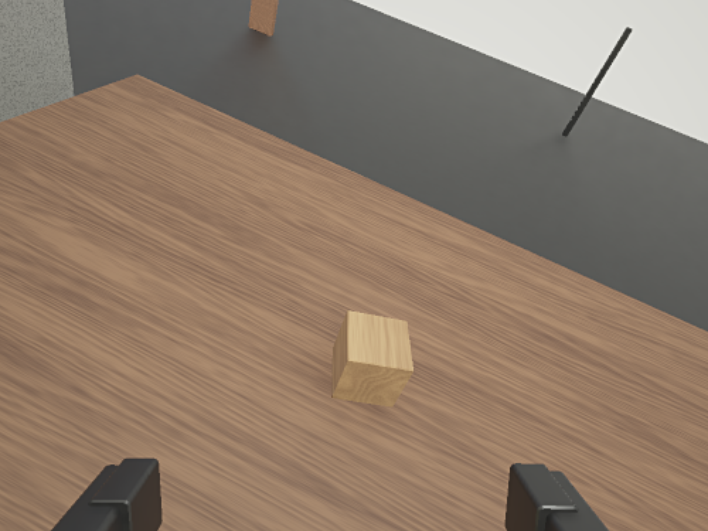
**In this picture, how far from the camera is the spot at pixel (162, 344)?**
about 24.5 cm

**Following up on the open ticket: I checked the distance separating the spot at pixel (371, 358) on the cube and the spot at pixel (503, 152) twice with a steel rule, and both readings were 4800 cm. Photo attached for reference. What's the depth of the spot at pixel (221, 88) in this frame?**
about 236.1 cm

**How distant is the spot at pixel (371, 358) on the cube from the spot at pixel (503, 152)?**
4800 cm can't be right. It looks like about 269.5 cm.

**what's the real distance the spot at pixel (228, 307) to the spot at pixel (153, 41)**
about 274.3 cm

